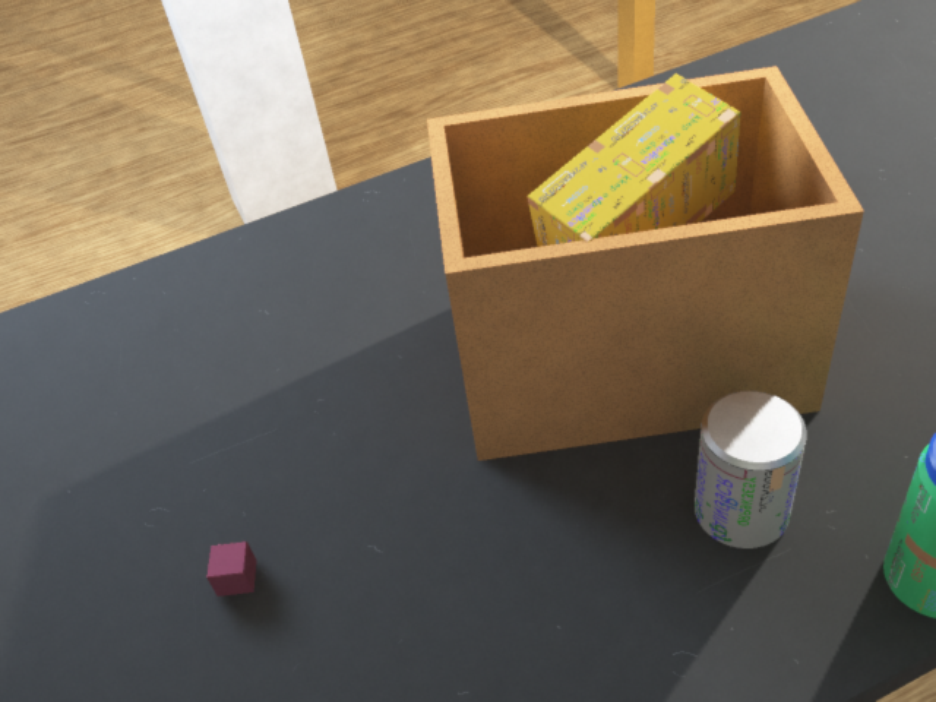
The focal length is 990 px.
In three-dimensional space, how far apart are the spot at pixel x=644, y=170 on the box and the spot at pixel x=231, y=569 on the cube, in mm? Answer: 443
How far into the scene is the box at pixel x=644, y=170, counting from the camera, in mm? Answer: 738
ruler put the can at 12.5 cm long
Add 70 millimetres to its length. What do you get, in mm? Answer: 195
